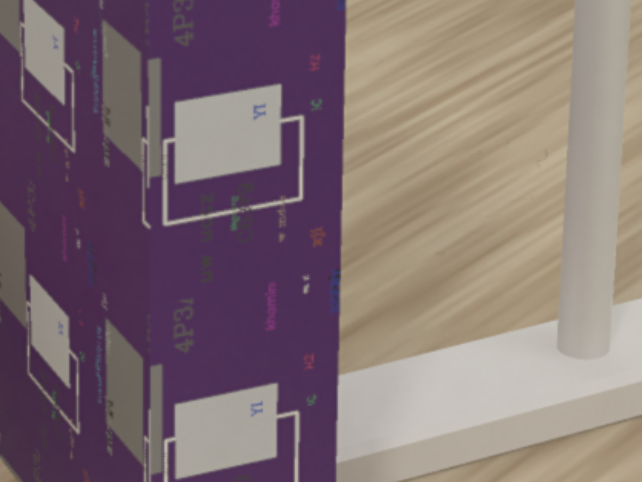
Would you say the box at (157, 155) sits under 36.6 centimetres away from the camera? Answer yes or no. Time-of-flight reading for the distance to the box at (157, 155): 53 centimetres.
no
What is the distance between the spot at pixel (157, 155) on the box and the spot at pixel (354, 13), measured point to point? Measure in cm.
34.1
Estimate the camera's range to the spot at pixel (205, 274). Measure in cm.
54.4
